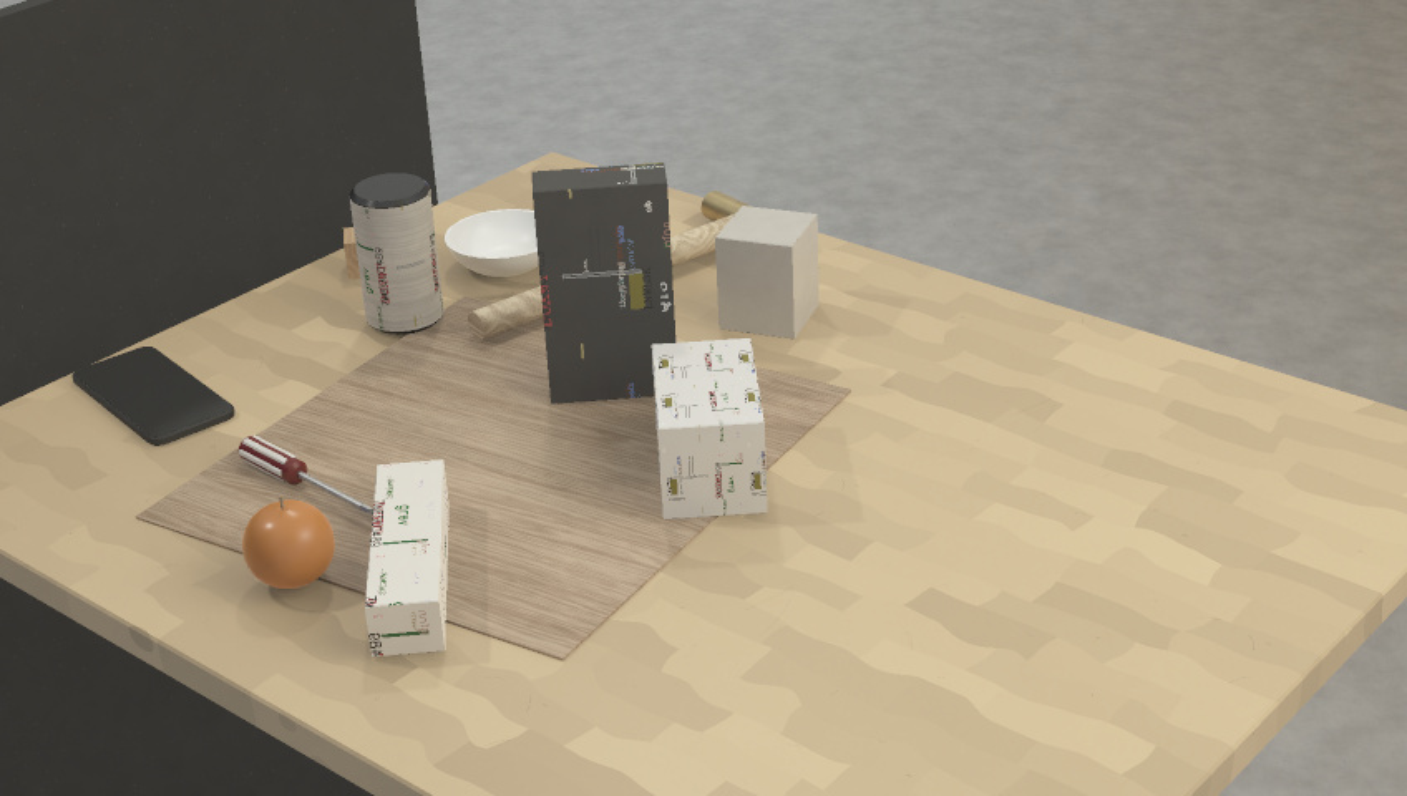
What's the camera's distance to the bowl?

That's 1.94 m.

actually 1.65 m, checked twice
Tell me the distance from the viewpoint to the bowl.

The camera is 1.65 m from the bowl.

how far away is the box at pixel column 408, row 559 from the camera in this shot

1.21 m from the camera.

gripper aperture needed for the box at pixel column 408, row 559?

0.04 m wide.

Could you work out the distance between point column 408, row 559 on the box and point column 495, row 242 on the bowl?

I get 0.49 m.

